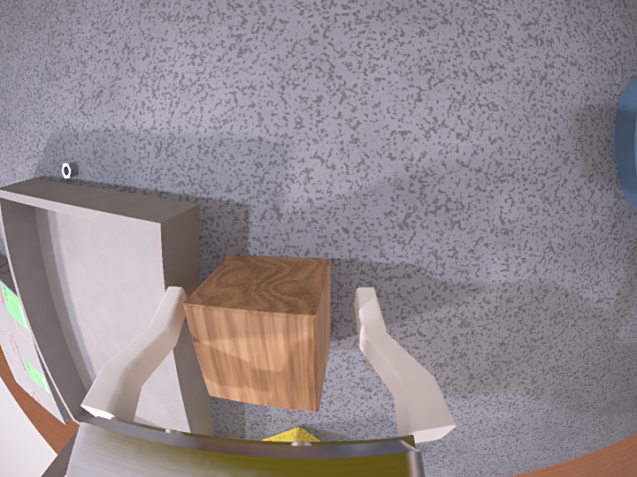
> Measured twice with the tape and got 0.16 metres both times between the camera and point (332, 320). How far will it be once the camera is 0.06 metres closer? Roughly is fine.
0.1 metres
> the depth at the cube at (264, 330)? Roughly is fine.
around 0.11 metres
